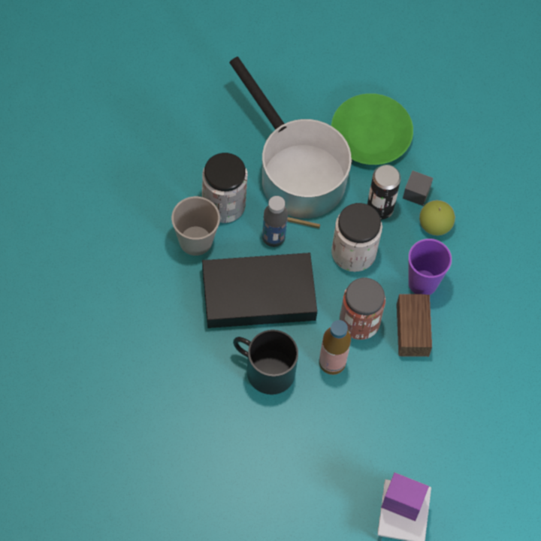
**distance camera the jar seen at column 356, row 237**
3.04 metres

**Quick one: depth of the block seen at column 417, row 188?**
3.19 metres

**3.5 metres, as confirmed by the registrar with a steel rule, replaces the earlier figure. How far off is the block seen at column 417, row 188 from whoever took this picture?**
3.5 metres

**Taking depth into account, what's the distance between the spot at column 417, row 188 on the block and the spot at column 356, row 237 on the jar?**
0.24 metres

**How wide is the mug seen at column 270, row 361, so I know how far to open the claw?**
0.11 metres

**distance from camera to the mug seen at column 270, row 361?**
3.38 metres

